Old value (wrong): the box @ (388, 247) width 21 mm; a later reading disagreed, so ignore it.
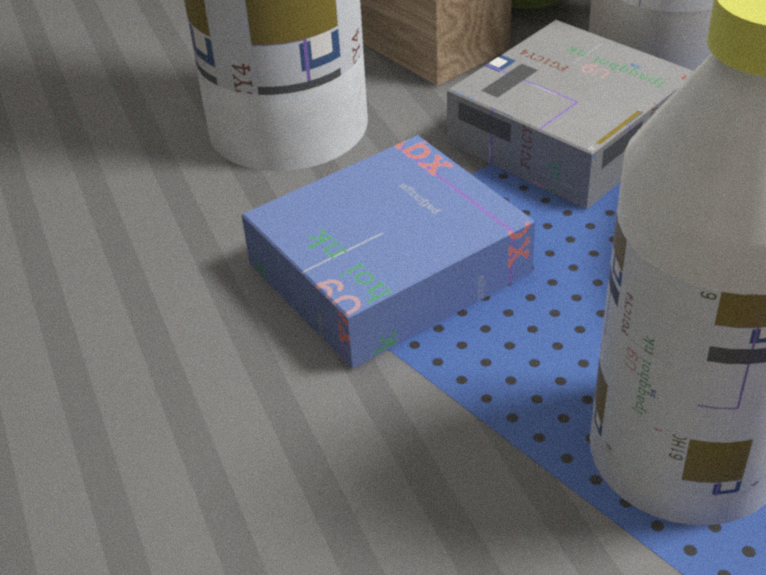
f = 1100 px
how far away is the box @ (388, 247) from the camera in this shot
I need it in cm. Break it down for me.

True size ≈ 9.2 cm
Edges: (284, 298), (489, 187)
Size in the image = √((489 − 284)² + (298 − 187)²) = 233 px
Distance from the camera = focal length × true size / size in the image = 1100 × 9.2 / 233 = 43.4 cm
